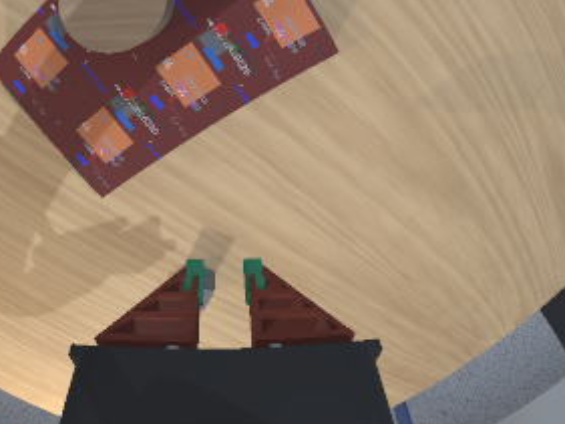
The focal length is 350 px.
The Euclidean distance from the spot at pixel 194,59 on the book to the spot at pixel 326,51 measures 8 cm.
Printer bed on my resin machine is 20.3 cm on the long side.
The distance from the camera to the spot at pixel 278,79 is 20.4 cm.
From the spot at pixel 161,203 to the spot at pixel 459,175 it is 25.8 cm.
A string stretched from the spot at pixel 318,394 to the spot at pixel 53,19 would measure 23.5 cm.
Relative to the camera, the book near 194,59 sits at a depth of 18.9 cm.
